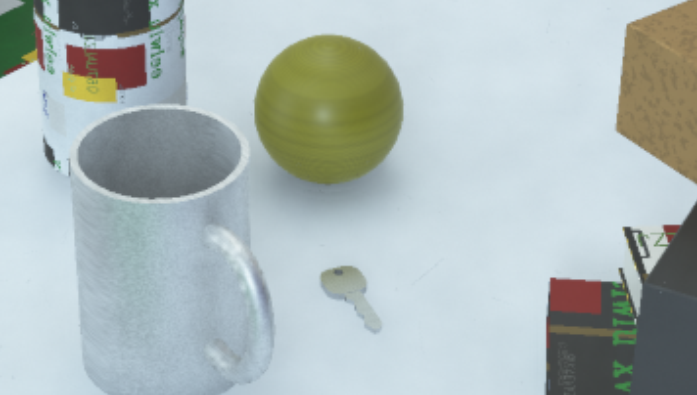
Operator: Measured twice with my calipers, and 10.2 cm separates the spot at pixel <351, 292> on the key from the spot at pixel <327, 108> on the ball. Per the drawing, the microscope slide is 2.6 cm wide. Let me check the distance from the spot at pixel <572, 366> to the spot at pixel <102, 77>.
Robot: around 29.9 cm
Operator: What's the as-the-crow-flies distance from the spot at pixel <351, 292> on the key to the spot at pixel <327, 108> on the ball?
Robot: 10.2 cm
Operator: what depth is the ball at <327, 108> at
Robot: around 115 cm
